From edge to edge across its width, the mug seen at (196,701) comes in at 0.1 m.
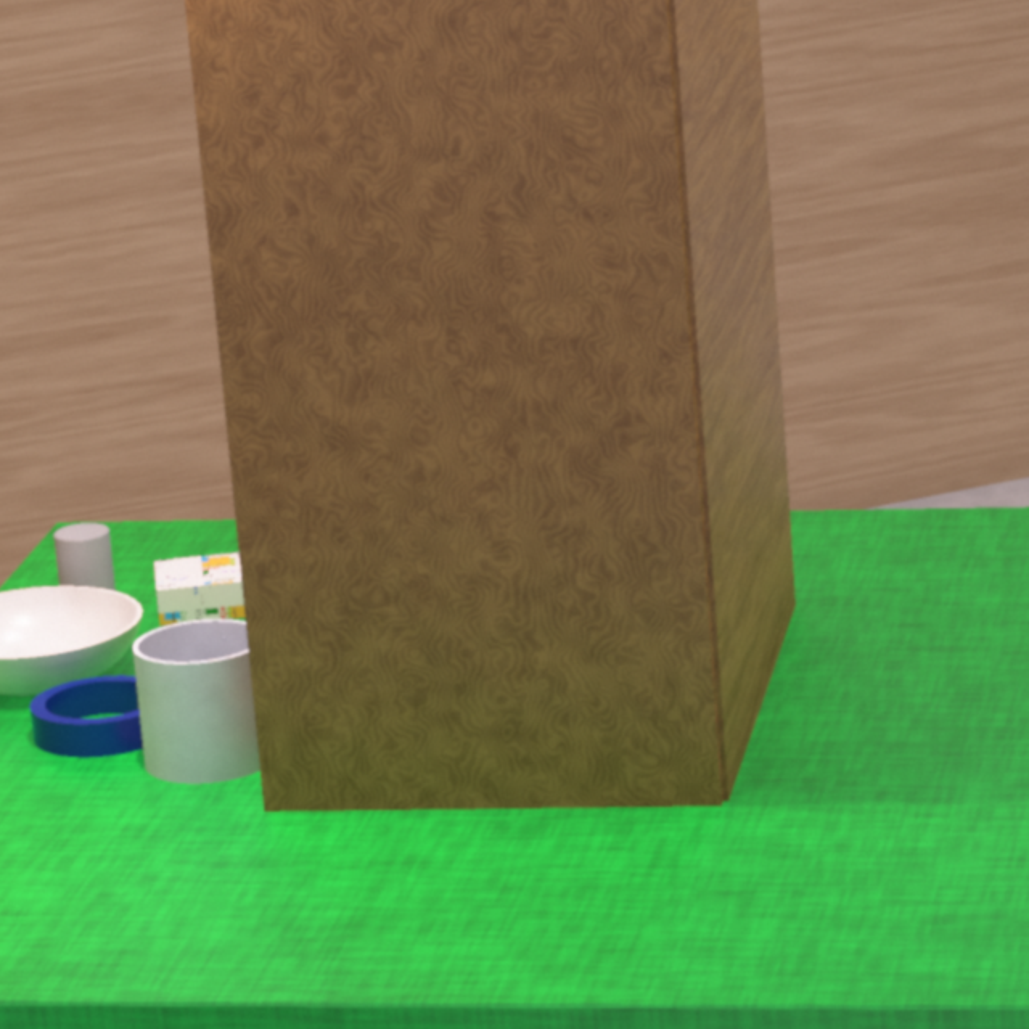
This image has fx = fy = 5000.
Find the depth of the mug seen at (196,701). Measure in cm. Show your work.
Actual size ≈ 10.0 cm (given)
Edge pixels: (140, 708), (251, 697)
Size in the image = √((251 − 140)² + (708 − 697)²) = 112 px
Distance = focal length × actual size ÷ size in the image = 5000 × 10.0 ÷ 112 = 446.4 cm
